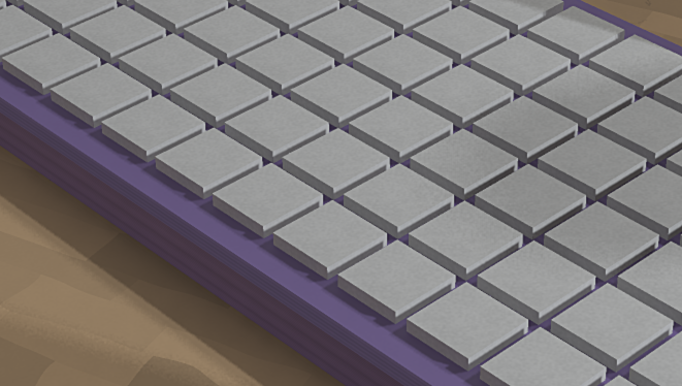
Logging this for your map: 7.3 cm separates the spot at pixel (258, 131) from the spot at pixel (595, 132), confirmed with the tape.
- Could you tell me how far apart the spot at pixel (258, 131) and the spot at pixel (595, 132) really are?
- 7.3 cm
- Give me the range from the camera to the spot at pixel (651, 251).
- about 36.3 cm
